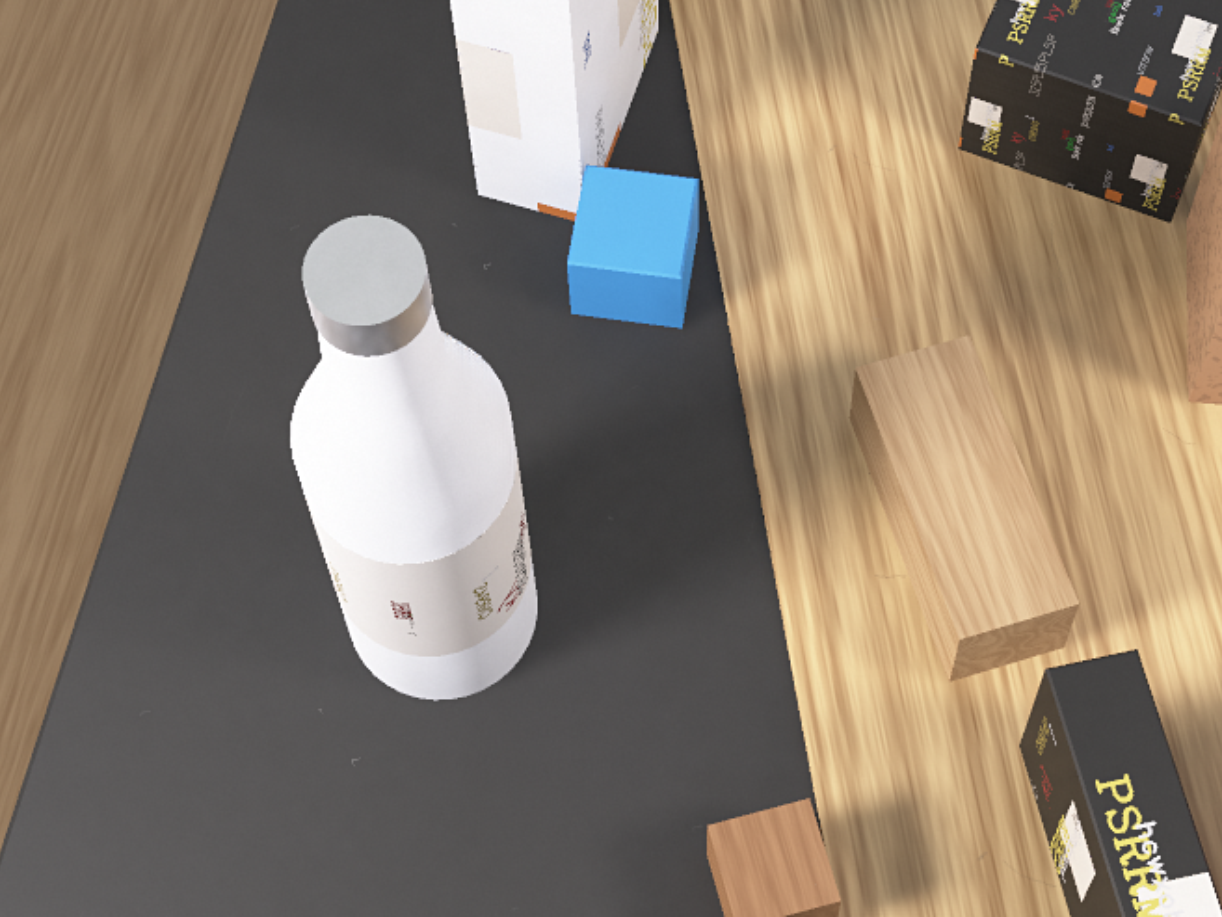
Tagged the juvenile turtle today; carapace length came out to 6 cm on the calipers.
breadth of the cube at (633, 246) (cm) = 4
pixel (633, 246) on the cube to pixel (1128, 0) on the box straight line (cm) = 18
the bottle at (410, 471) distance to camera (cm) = 70
